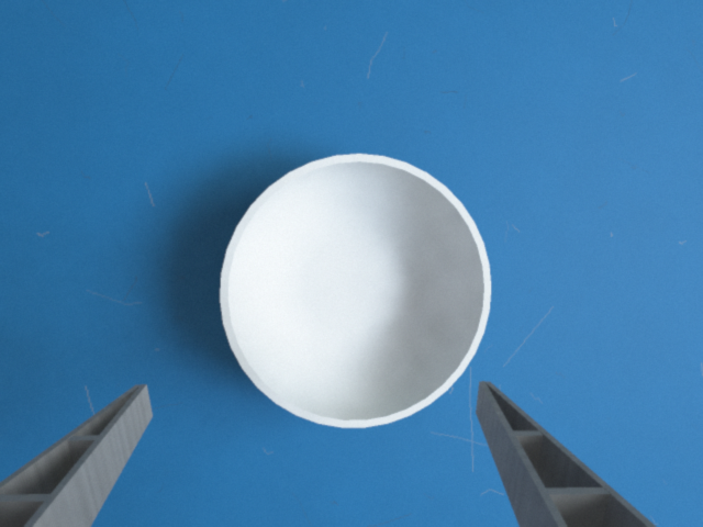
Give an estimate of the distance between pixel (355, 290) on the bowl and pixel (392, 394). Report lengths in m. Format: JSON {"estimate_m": 0.049}
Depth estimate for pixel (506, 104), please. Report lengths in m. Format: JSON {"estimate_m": 0.217}
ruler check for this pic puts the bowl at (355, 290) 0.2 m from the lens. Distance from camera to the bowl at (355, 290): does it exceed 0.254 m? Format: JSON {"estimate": false}
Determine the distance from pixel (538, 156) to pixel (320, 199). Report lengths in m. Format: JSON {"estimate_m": 0.112}
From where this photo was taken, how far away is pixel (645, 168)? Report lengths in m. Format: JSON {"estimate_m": 0.225}
